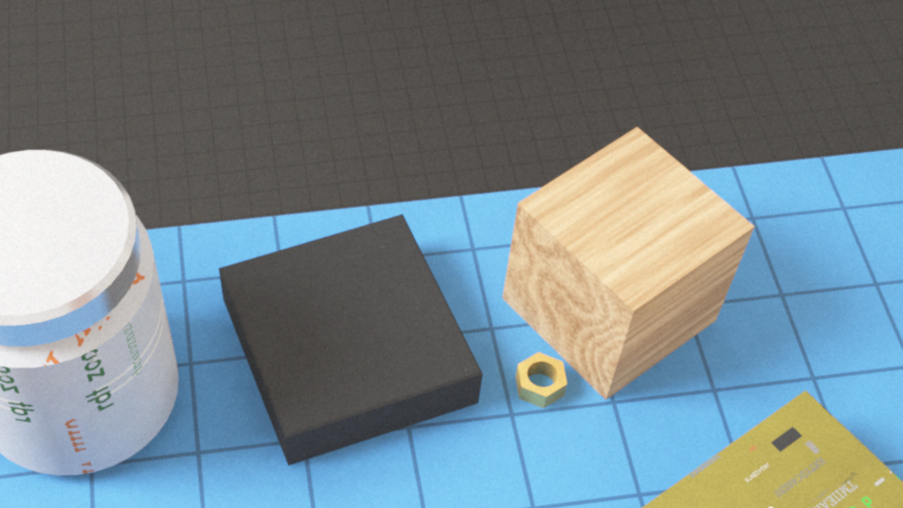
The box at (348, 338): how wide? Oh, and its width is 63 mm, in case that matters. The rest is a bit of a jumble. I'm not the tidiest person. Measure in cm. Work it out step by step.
Actual size ~ 6.3 cm (your figure)
Answer: 6.3 cm
